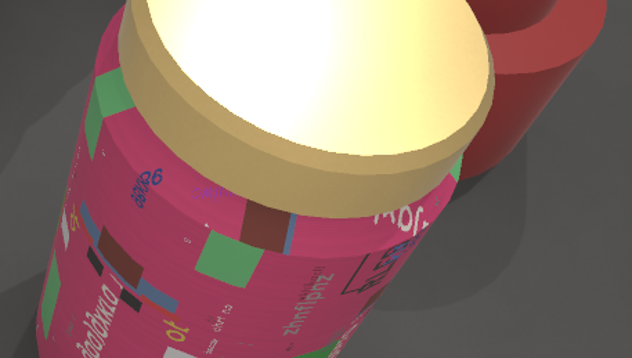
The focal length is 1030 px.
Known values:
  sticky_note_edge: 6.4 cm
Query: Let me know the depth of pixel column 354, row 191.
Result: 15.2 cm
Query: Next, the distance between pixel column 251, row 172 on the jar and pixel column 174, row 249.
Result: 2.3 cm
